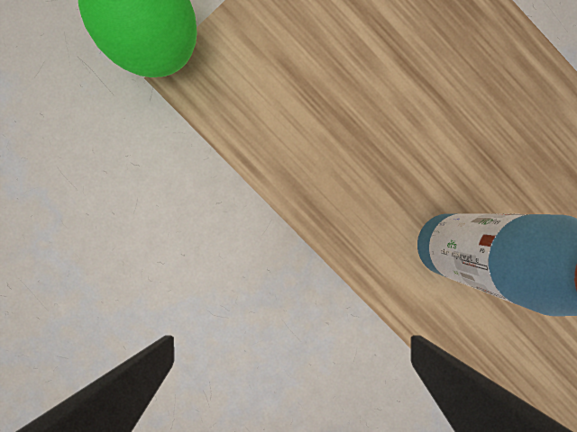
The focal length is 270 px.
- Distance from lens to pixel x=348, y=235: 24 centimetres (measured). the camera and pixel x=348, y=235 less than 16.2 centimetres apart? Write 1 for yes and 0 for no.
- 0
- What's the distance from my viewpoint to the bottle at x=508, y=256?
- 14.7 centimetres.
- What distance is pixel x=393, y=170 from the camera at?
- 24.1 centimetres.
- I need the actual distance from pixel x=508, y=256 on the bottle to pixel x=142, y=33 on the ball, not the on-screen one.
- 25.3 centimetres.
